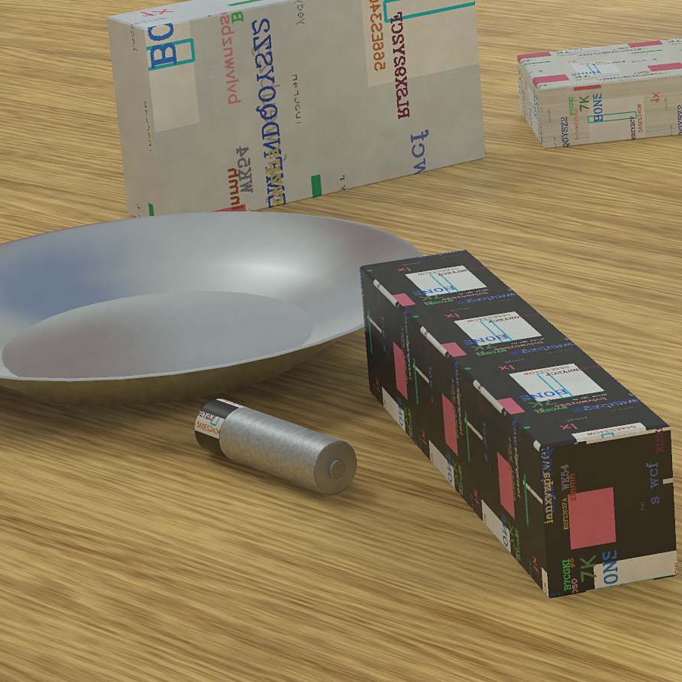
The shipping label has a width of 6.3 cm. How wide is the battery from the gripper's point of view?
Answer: 1.8 cm
